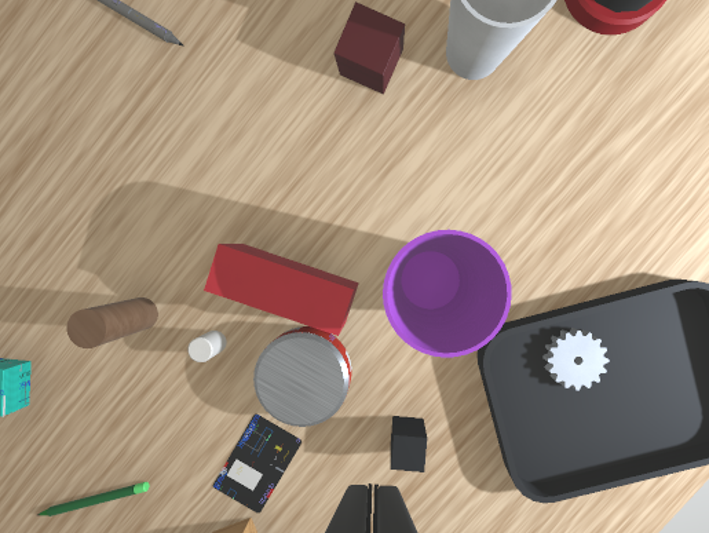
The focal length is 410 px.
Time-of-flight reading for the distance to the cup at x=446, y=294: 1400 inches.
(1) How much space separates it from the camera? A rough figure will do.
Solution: It looks closer to 15 inches, so I'd double-check that 1400 inches.
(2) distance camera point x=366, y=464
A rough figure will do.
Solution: 16 inches
